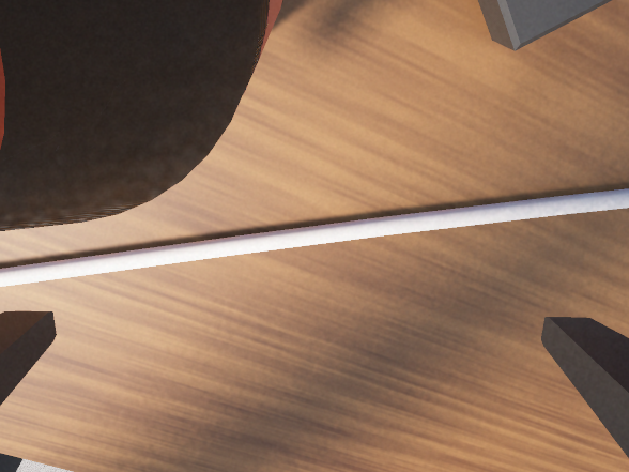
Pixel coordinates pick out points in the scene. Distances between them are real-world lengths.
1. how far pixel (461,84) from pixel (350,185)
Straight-line distance, pixel (461,84) to pixel (350,185): 42 millimetres.
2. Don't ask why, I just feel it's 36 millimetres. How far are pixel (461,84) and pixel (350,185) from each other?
From pixel (461,84) to pixel (350,185) it is 42 millimetres.
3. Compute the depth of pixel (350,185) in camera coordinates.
The distance between the lens and pixel (350,185) is 158 millimetres.
